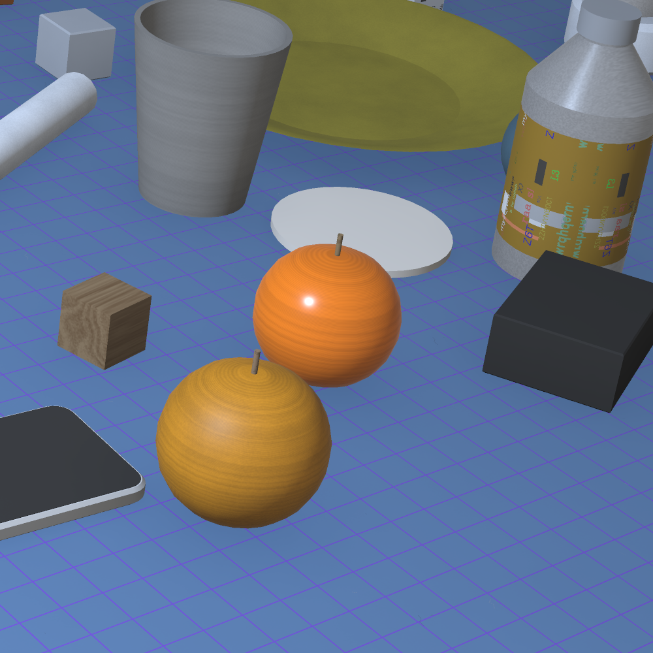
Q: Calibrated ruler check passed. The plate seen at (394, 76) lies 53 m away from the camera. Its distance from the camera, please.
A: 53 m can't be right. It looks like about 53.2 in.
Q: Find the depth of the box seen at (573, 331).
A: Estimated at 40.8 in.
